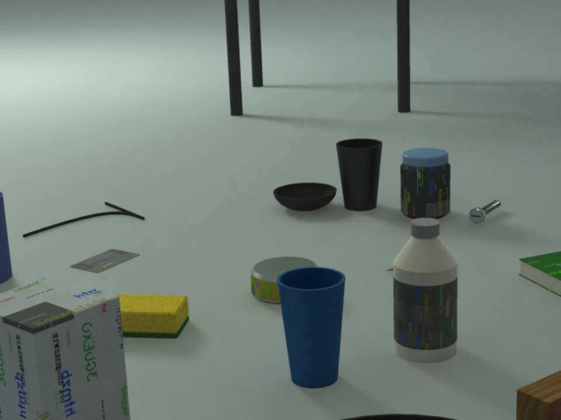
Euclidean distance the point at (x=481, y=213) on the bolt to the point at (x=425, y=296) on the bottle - 500 mm
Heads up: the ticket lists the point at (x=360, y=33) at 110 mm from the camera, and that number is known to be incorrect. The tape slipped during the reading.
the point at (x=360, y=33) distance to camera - 3795 mm
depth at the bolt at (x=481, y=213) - 1562 mm
